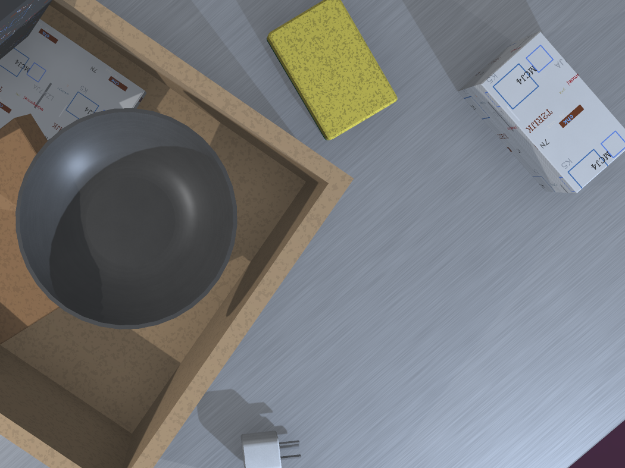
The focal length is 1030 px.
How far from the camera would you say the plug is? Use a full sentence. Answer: Relative to the camera, the plug sits at a depth of 0.897 m.
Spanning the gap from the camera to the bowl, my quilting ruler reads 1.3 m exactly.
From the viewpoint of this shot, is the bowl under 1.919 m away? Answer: Yes
